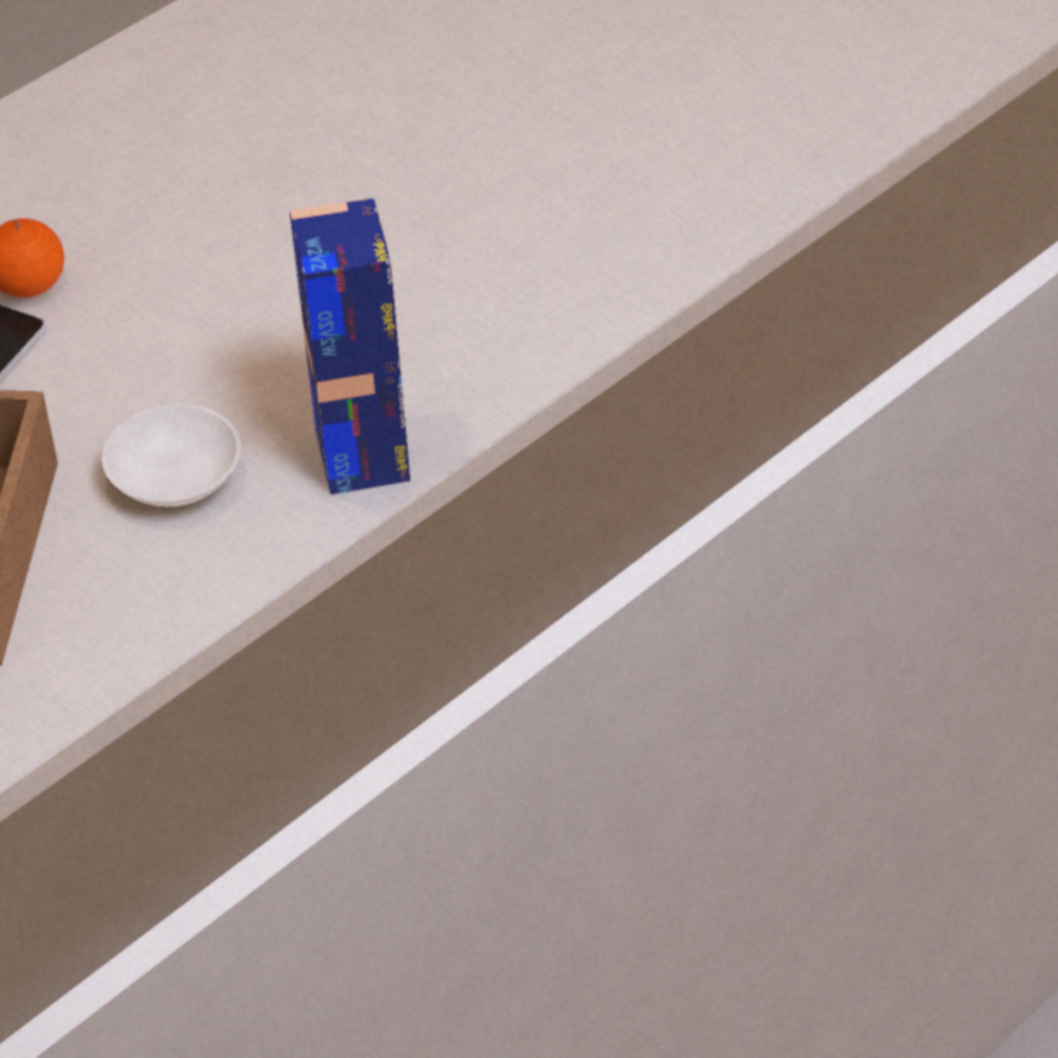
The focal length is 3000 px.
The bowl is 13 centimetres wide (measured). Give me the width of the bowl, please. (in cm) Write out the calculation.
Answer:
Real size = 13.0 cm (your figure)
So the width is 13.0 cm.
